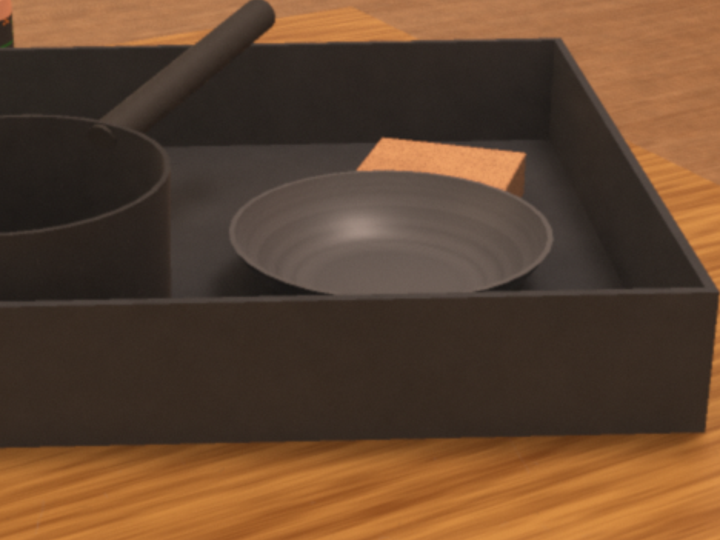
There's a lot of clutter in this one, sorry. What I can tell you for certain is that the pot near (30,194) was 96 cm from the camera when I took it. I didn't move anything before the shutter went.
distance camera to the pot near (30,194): 96 cm
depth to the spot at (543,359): 80.7 cm
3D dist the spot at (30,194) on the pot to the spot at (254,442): 23.7 cm
